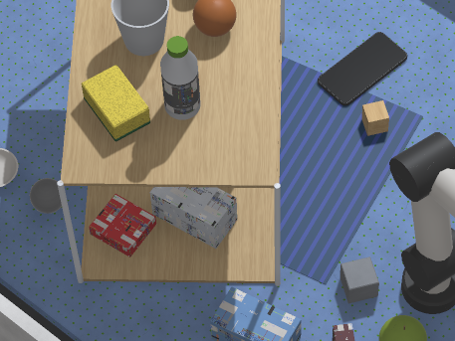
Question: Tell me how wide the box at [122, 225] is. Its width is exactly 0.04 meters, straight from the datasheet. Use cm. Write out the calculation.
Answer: Physical span = 4.0 cm (given)
So the width is 4.0 cm.
